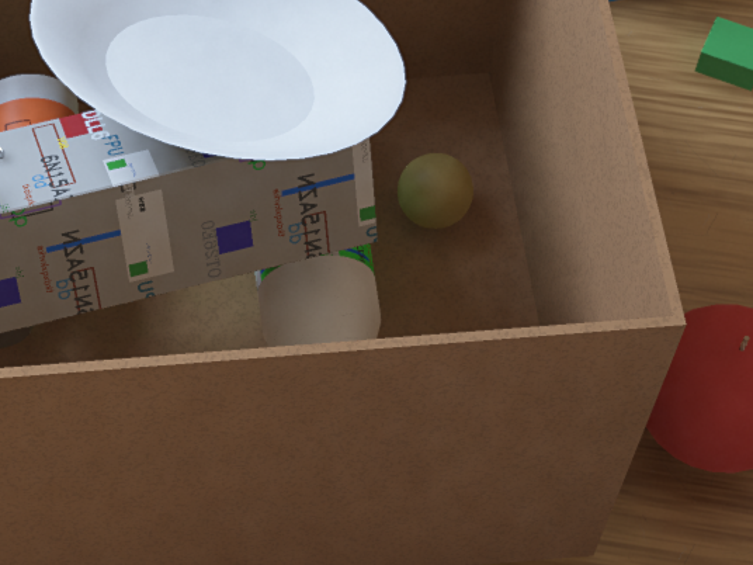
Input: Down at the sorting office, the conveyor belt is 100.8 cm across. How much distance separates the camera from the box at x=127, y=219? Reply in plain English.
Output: The distance between the lens and the box at x=127, y=219 is 95.3 cm.
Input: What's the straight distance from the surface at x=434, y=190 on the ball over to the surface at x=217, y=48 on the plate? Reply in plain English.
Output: A straight line from the surface at x=434, y=190 on the ball to the surface at x=217, y=48 on the plate would be 16.7 cm long.
